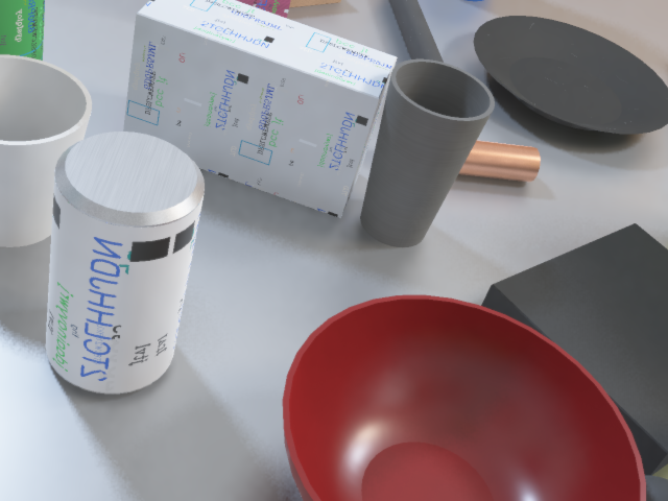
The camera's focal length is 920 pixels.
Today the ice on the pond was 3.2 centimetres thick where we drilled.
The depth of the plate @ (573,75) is 85.7 centimetres.
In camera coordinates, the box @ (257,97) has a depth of 58 centimetres.
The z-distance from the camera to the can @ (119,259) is 40.6 centimetres.
